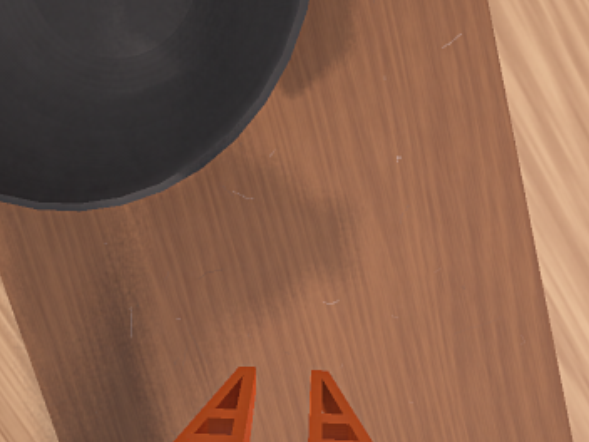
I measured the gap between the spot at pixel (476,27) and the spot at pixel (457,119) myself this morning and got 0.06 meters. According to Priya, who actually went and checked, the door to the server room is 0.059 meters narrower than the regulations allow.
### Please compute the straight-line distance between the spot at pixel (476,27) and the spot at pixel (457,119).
0.06 meters

